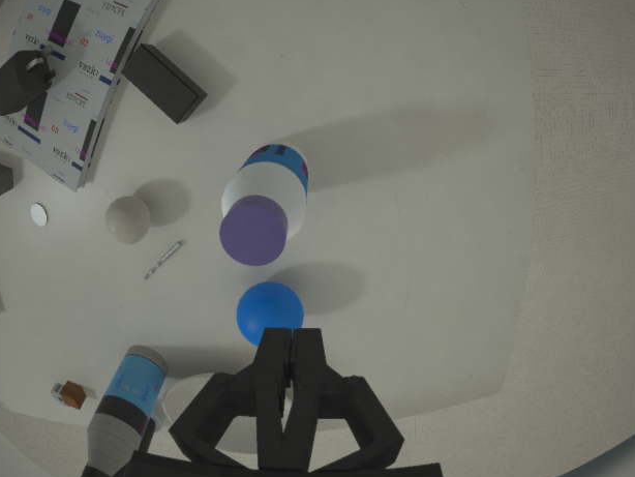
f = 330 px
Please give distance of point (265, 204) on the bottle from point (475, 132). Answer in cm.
18.1 cm
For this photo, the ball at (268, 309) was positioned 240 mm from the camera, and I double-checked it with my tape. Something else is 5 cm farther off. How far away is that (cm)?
29 cm
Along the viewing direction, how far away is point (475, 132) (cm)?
22.5 cm
